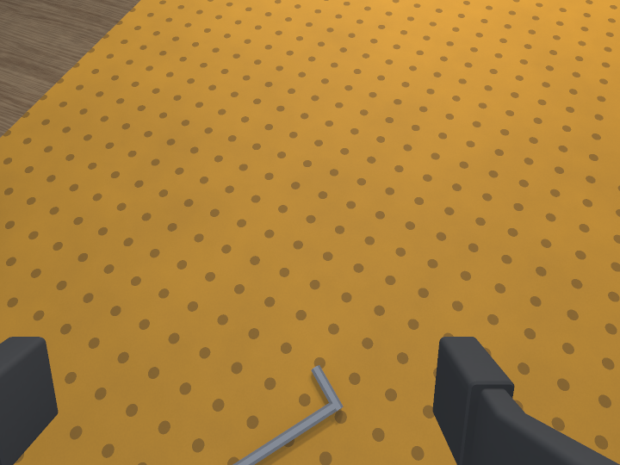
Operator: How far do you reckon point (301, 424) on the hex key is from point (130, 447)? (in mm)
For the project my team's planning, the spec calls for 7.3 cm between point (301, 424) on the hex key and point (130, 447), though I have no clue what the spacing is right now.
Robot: 88 mm
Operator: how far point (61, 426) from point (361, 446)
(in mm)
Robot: 155 mm
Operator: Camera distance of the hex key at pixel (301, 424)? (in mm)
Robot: 198 mm
